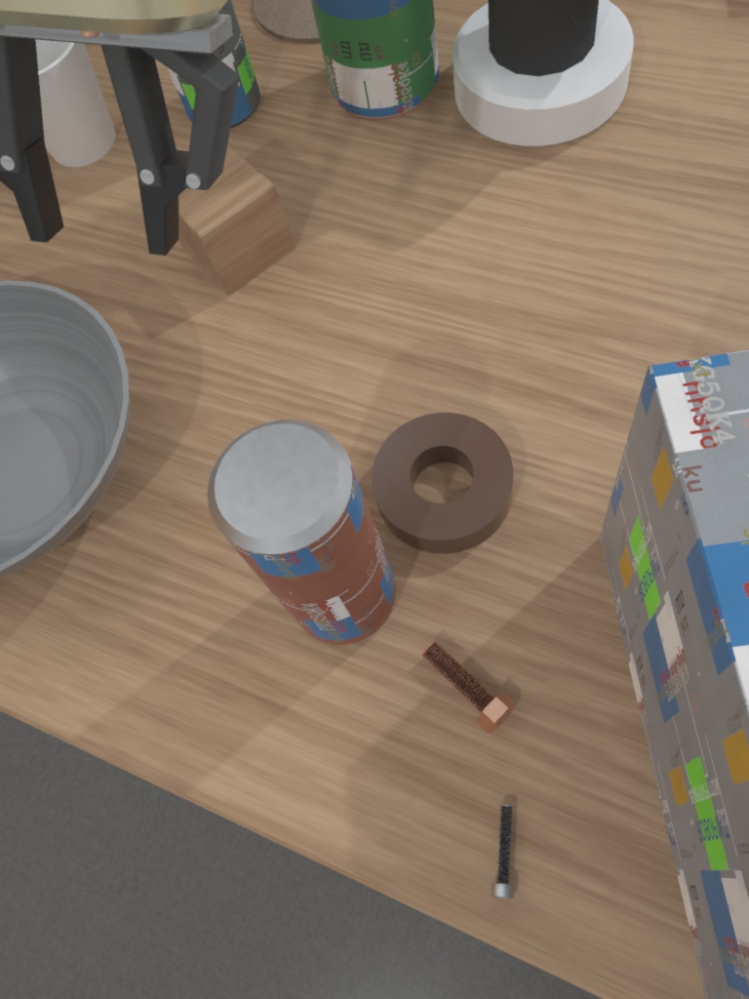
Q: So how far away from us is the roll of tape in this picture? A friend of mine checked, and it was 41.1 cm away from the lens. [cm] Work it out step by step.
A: Distance from the camera ≈ 41.1 cm (as stated)
There's nothing to calculate: the depth is 41.1 cm.
